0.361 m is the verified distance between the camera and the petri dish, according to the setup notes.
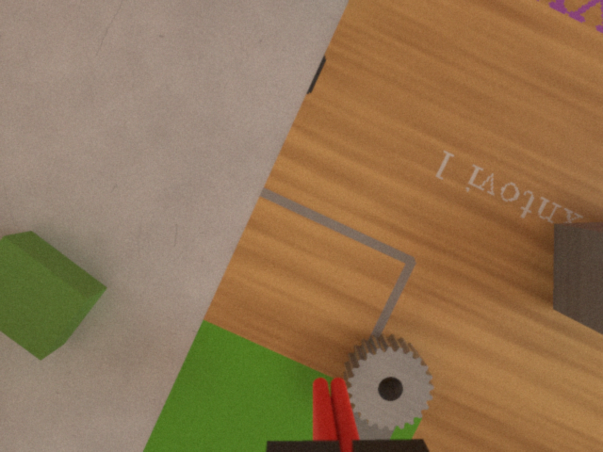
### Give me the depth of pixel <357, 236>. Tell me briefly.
Approximately 0.175 m.

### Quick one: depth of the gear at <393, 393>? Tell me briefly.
About 0.171 m.

